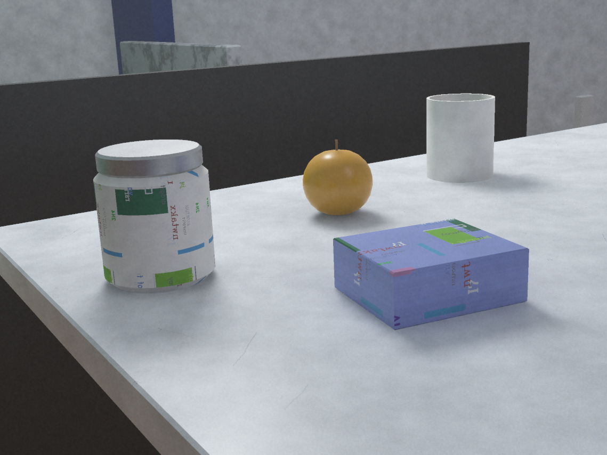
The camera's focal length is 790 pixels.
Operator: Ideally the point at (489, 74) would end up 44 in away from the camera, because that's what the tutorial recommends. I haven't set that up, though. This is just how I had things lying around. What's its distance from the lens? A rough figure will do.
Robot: Approx. 54 in.
